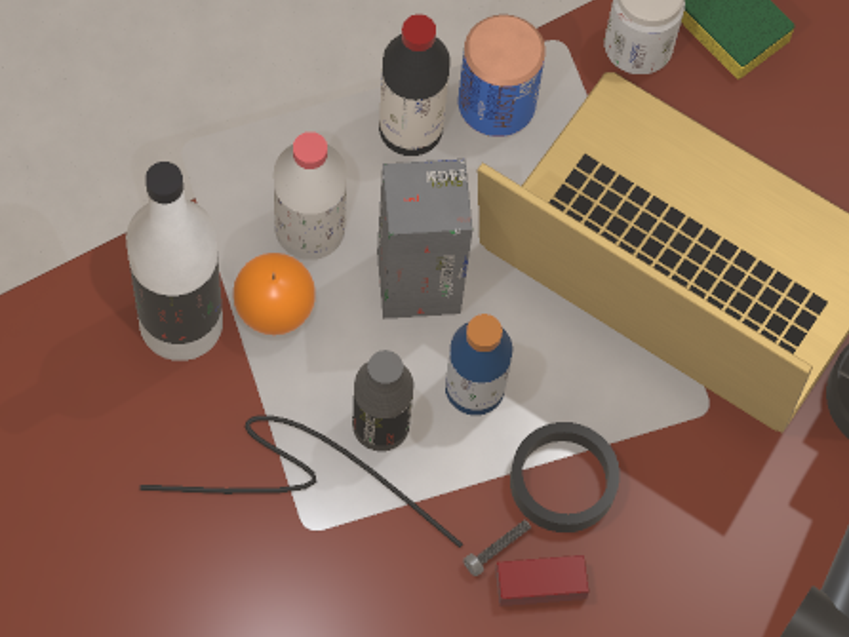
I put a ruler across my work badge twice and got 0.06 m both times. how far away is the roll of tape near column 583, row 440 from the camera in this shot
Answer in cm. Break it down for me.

Real size: about 9.5 cm
Edge pixels: (511, 477), (619, 477)
Size in pixels = 619 - 511 = 108 px
Focal length: about 2530 px
Depth = focal length * real size / size in pixels = 2530 * 9.5 / 108 = 222.5 cm
